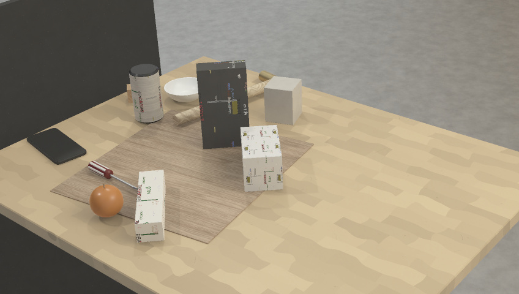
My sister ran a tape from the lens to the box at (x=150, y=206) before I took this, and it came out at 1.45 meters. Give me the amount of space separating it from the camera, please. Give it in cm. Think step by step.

Distance from the camera ≈ 145.0 cm (as stated)
So the depth is 145.0 cm.
